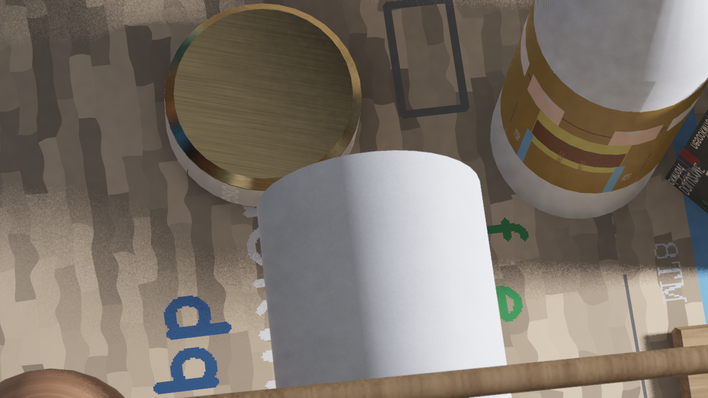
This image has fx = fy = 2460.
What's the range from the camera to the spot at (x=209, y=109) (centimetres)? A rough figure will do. 105 cm.
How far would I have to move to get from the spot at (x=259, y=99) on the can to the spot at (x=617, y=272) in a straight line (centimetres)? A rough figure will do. 17 cm.
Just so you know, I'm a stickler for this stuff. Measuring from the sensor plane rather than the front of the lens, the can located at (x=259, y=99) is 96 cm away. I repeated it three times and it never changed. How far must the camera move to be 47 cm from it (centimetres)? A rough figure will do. 49 cm.
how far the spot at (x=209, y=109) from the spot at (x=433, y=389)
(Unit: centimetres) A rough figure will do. 33 cm.
